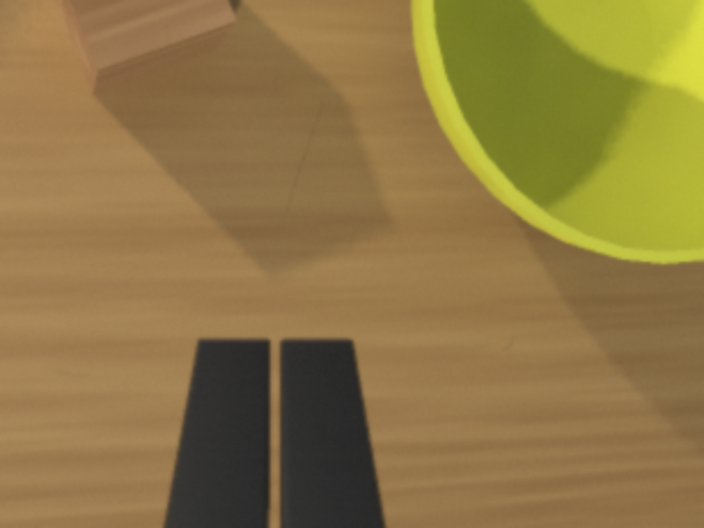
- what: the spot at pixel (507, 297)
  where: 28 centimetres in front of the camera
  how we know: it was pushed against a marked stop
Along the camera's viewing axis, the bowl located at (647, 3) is 28.9 centimetres out.
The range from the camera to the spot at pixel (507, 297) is 28 centimetres.
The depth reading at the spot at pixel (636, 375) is 29.4 centimetres.
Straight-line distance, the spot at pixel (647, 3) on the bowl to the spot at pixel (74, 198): 18.2 centimetres.
